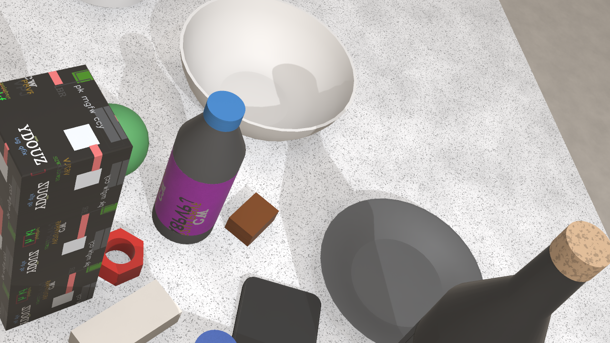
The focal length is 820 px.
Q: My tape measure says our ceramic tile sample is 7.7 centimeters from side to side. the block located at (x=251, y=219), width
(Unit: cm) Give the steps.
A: Distance from the camera ≈ 74.6 cm
Edges: (239, 207), (263, 230)
Size in pixels = sqrt((263 - 239)^2 + (230 - 207)^2) = 33 px
True size = distance from the camera * size in pixels / focal length = 74.6 * 33 / 820 = 3.0 cm
